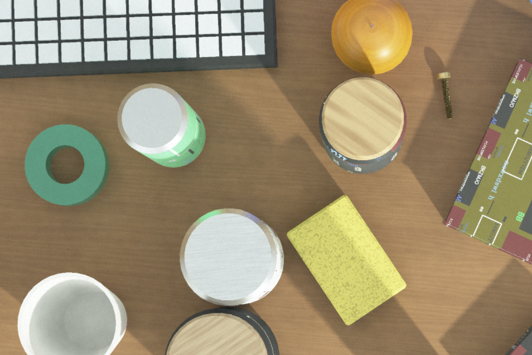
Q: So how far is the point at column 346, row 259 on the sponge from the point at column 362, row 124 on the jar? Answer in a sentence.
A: The 3D distance between the point at column 346, row 259 on the sponge and the point at column 362, row 124 on the jar comes to 13.6 cm.
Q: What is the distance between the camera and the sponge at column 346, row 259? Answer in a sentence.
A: Relative to the camera, the sponge at column 346, row 259 sits at a depth of 119.6 cm.
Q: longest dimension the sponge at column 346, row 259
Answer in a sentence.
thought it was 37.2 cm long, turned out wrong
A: The span of the sponge at column 346, row 259 along its longest direction is 9 cm.
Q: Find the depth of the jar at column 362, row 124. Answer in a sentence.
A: Measured from the camera, the jar at column 362, row 124 is 111.1 cm away.
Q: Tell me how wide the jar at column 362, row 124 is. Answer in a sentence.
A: The true width of the jar at column 362, row 124 is 6.6 cm.
